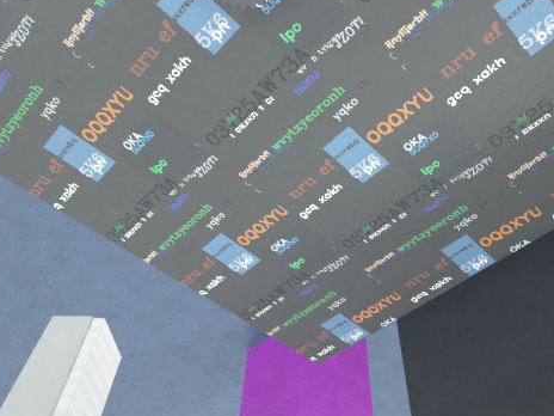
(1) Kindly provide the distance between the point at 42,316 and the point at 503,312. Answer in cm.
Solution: 157.5 cm
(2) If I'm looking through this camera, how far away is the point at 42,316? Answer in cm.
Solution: 174.9 cm
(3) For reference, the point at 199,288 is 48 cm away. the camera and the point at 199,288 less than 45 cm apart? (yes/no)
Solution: no
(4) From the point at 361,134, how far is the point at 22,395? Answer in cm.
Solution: 30.5 cm
